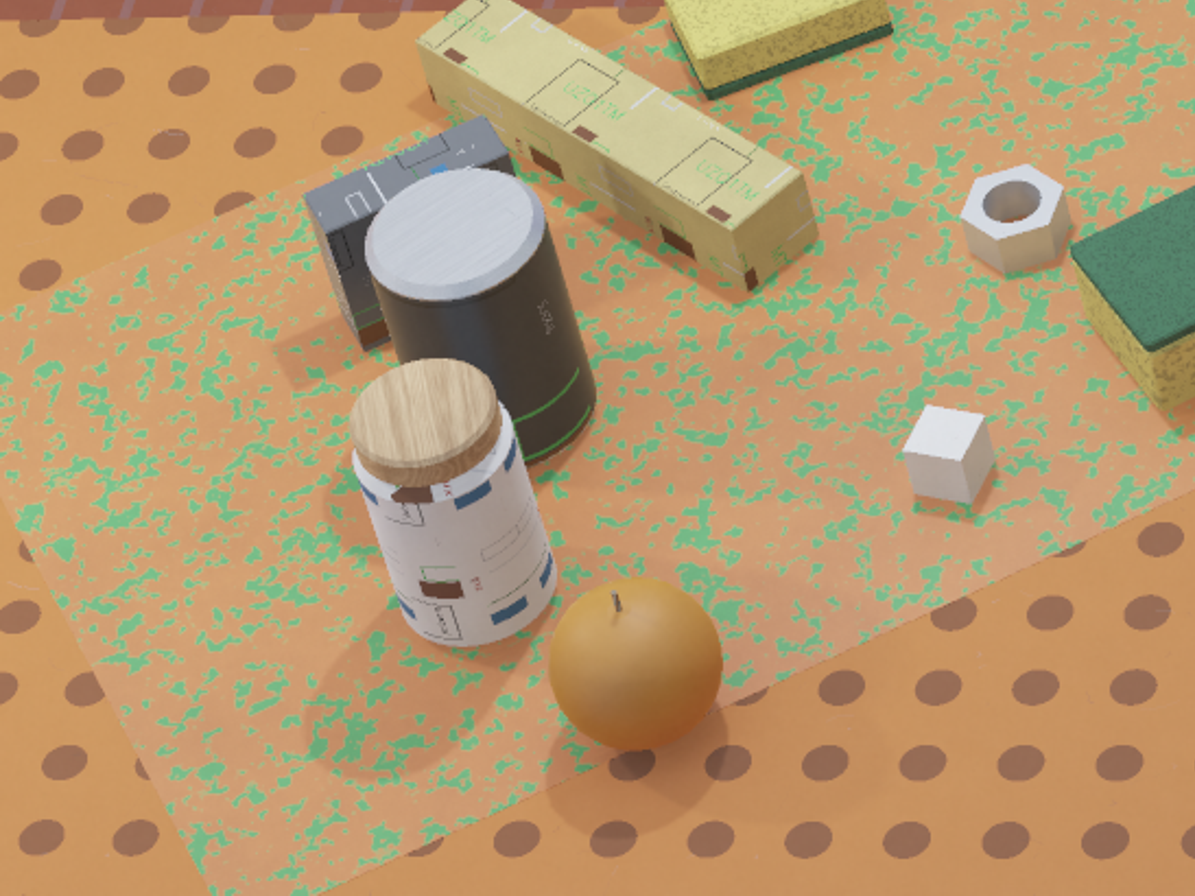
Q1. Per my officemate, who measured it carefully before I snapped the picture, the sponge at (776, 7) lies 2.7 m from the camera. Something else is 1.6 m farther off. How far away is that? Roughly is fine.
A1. 4.3 m

